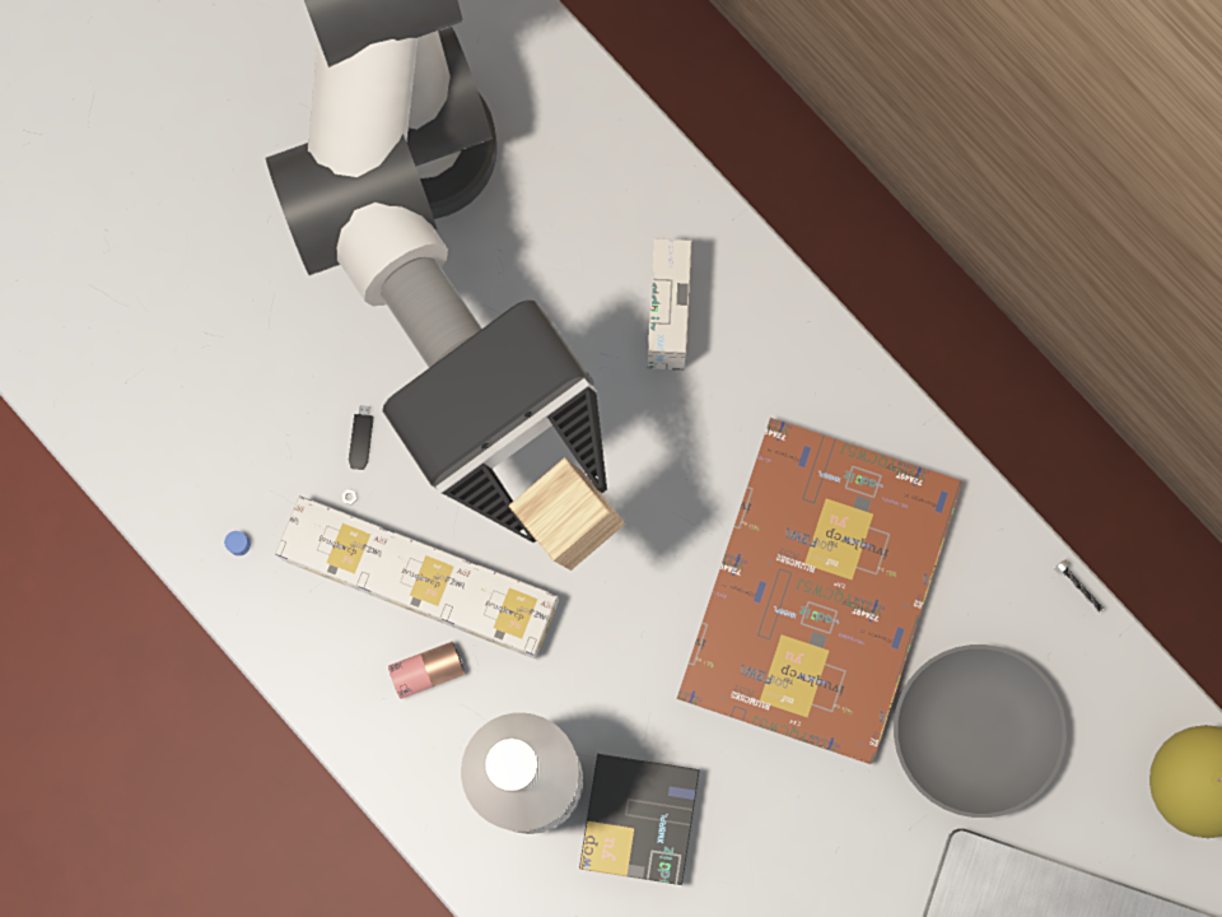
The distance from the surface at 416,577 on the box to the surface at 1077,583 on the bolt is 0.48m.
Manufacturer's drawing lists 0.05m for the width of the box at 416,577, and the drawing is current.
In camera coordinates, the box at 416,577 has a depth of 1.89m.
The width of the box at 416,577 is 0.05m.
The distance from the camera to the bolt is 1.92m.
